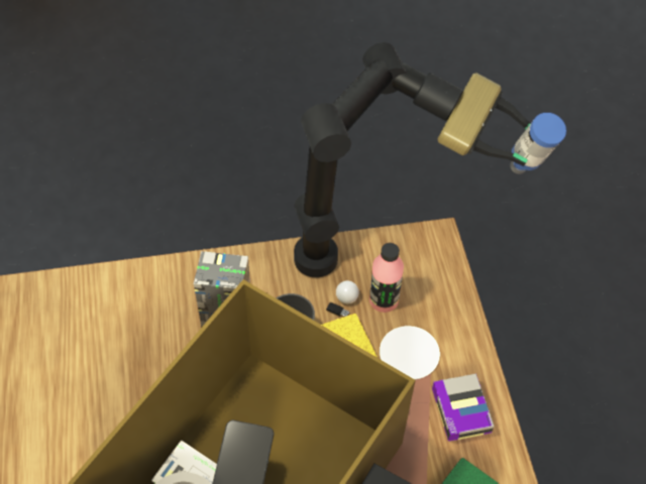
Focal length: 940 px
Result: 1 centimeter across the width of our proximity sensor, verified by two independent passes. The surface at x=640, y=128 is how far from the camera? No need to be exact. ~298 centimeters.
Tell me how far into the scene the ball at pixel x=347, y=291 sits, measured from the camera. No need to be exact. ~162 centimeters.
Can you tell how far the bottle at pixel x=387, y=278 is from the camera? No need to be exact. ~155 centimeters.
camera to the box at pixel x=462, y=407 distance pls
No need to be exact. ~150 centimeters.
